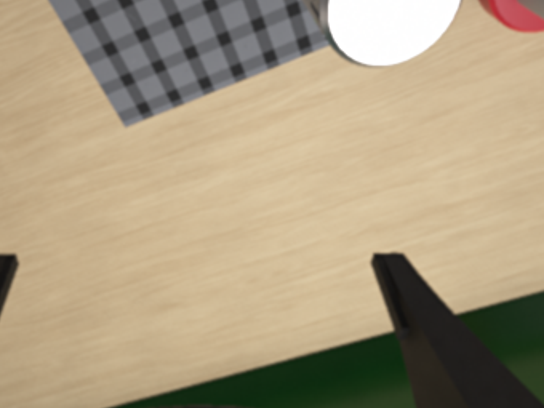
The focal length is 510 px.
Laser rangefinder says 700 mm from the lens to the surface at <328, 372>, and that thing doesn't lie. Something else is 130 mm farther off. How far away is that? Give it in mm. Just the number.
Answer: 830
